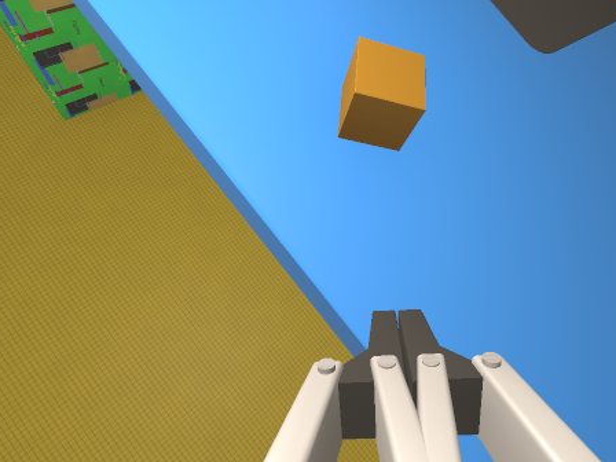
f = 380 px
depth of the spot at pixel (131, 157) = 104 cm
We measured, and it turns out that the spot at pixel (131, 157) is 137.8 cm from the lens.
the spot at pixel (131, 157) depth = 137.8 cm
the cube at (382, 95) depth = 22.7 cm
